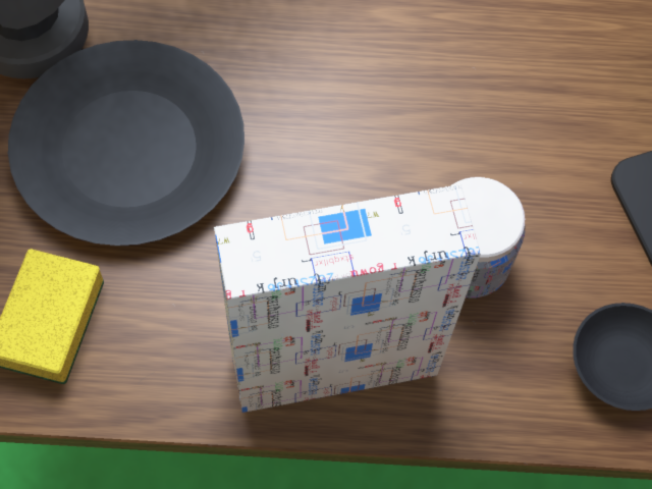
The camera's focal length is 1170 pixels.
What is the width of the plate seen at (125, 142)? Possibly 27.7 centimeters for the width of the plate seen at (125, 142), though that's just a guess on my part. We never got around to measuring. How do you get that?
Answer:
Distance from the camera ≈ 118.6 cm
Edges: (8, 142), (243, 142)
Size in the image = 243 − 8 = 235 px
Real size = distance from the camera × size in the image ÷ focal length = 118.6 × 235 ÷ 1170 = 23.8 cm
